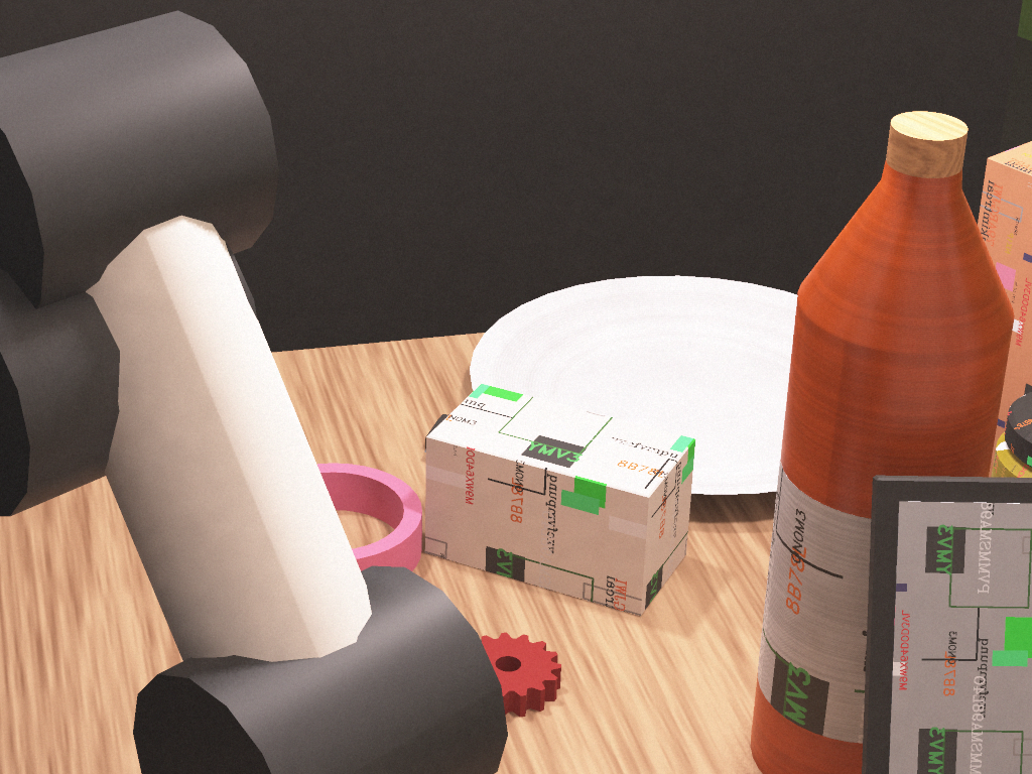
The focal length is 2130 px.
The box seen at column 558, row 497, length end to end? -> 14.1cm
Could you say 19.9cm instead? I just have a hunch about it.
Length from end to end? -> 14.1cm
